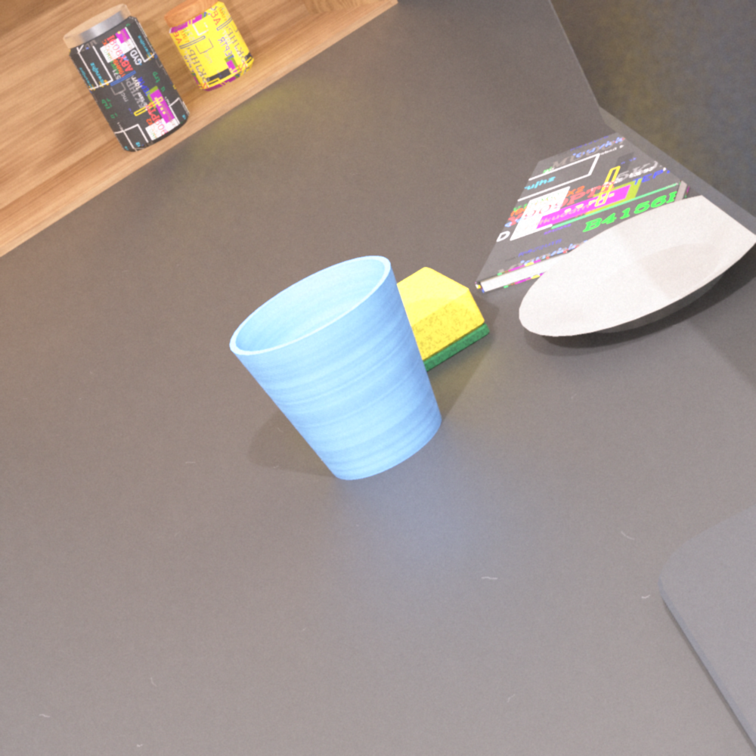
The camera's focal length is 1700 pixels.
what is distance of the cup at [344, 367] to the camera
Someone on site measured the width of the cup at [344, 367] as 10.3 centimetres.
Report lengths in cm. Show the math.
Actual span = 10.3 cm (from the question)
Endpoints: (282, 412), (413, 333)
Span in pixels = sqrt((413 - 282)^2 + (412 - 333)^2) = 153 px
Depth = focal length * actual span / span in pixels = 1700 * 10.3 / 153 = 114.4 cm
